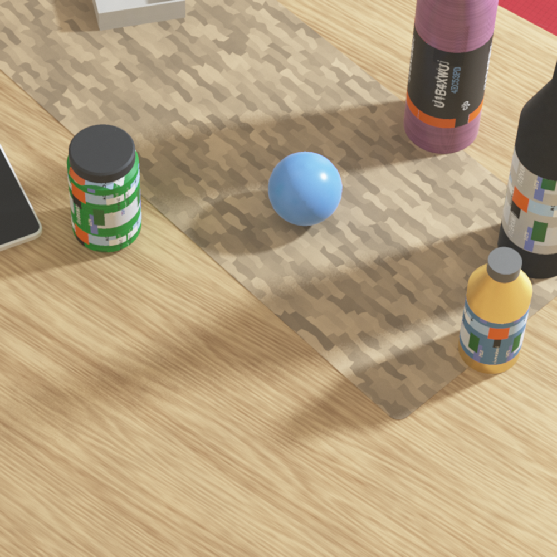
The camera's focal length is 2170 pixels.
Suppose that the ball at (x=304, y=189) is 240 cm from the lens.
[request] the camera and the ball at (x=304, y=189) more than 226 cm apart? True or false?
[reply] true
